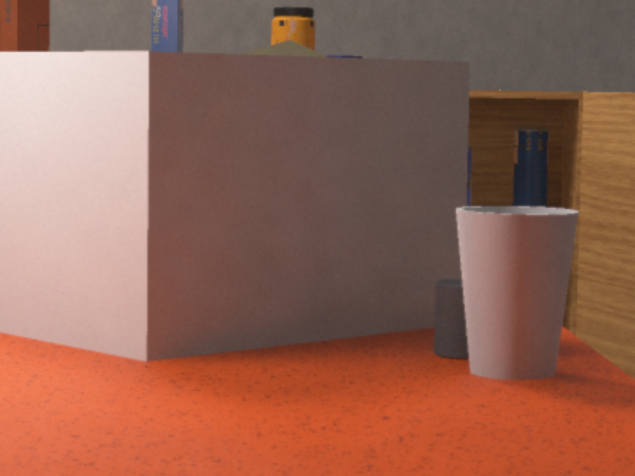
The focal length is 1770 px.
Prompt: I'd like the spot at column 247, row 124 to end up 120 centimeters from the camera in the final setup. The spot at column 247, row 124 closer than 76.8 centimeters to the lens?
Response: Nope

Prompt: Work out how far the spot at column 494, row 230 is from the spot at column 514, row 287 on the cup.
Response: Roughly 3.2 centimeters

